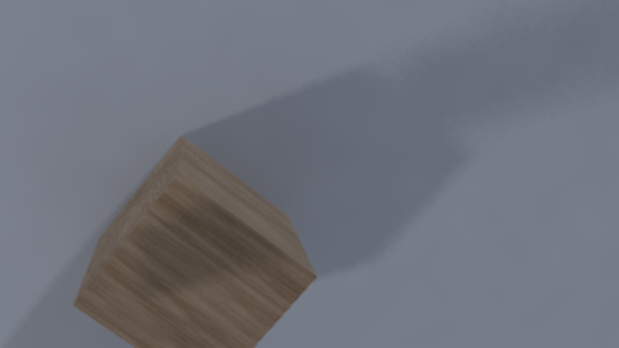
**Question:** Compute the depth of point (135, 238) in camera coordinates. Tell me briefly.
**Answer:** Close to 15.2 cm.

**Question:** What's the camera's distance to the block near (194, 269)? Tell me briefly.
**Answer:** That's 15.8 cm.

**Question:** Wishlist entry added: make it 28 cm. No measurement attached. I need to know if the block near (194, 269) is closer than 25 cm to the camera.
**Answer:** Yes.

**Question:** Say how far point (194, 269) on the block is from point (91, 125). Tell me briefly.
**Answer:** About 6.7 cm, straight-line.

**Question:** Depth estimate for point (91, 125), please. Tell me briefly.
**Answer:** Roughly 18.8 cm from the viewpoint.

